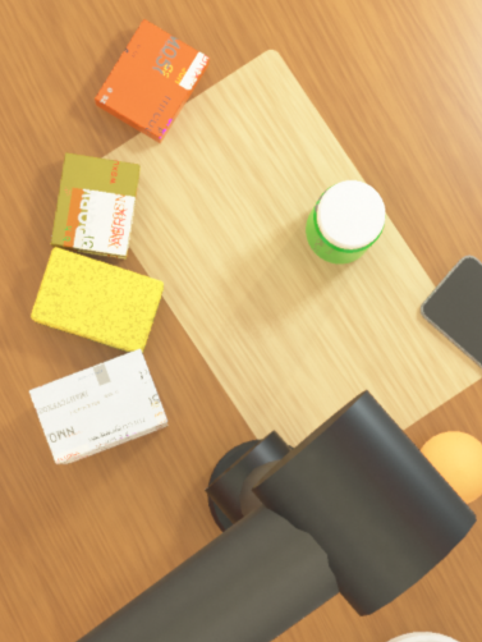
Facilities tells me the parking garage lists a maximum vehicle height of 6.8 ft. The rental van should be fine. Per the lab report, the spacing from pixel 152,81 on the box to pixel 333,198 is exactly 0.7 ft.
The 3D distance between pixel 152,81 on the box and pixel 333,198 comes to 0.7 ft.
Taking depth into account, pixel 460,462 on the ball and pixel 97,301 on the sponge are 1.2 ft apart.
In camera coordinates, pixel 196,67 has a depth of 4.9 ft.
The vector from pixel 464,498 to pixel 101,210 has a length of 1.4 ft.
